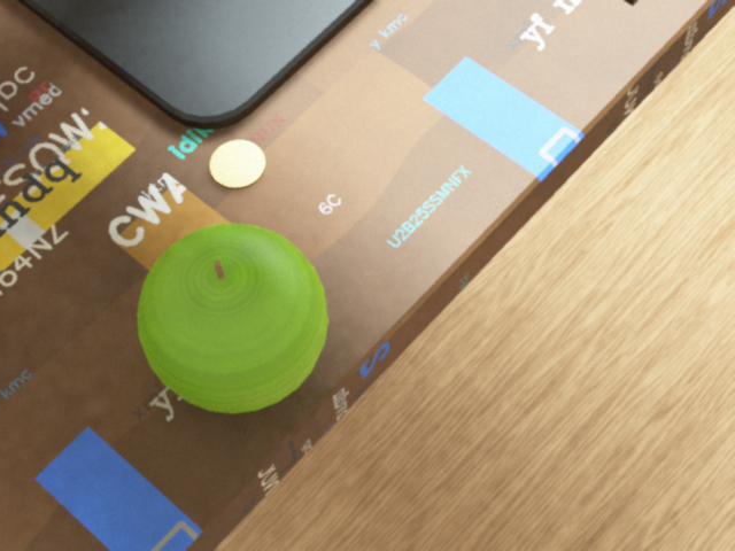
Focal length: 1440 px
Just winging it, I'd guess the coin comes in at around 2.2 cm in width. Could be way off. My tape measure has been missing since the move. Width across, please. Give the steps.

Distance: about 62.9 cm
Edge pixels: (210, 164), (264, 164)
Span in pixels = 264 - 210 = 54 px
Real span = distance * span in pixels / focal length = 62.9 * 54 / 1440 = 2.4 cm
